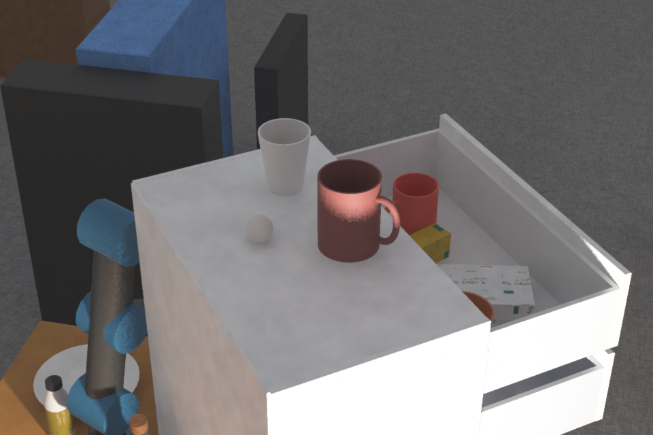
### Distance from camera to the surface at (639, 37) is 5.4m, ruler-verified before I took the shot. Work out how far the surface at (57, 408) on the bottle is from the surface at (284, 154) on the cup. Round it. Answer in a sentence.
The direct distance between the surface at (57, 408) on the bottle and the surface at (284, 154) on the cup works out to 0.7m.

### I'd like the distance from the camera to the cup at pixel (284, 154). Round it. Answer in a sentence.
Measured from the camera, the cup at pixel (284, 154) is 1.7m away.

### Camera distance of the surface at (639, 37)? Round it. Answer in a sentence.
Seen from the camera, the surface at (639, 37) lies at a depth of 5.4m.

